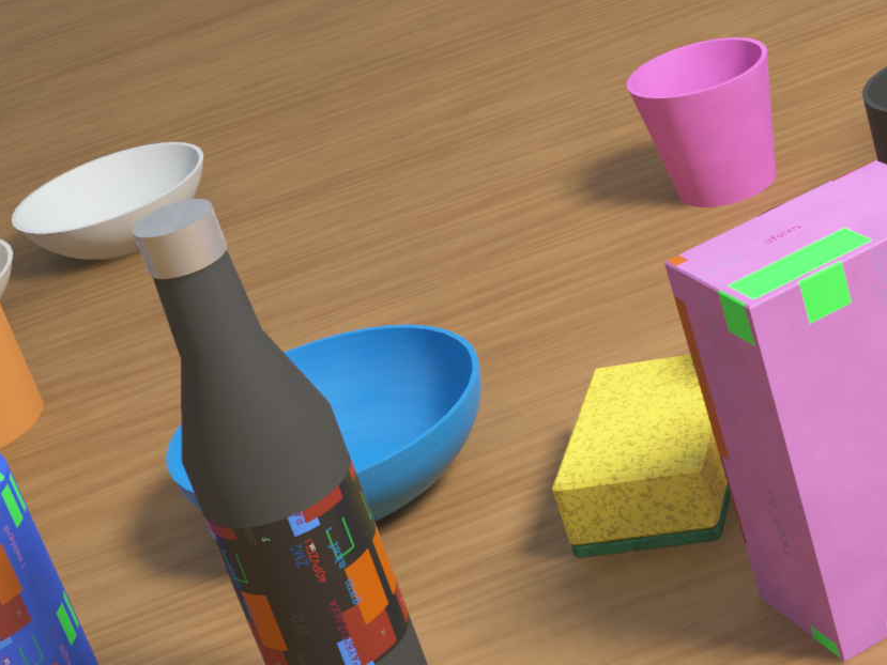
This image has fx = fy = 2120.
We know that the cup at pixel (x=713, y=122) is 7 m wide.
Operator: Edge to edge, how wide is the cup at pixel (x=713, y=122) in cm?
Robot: That 7 m doesn't fit this picture. I'd estimate 7 centimeters.
